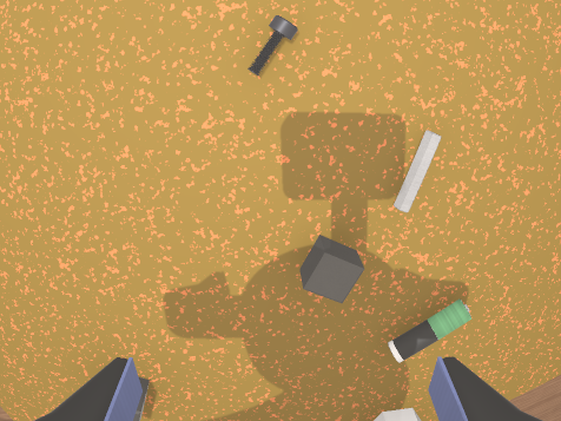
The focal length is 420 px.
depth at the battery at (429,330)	22 cm
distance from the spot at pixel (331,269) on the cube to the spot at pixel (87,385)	12.4 cm
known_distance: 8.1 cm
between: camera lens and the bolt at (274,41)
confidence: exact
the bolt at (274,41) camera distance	8.1 cm
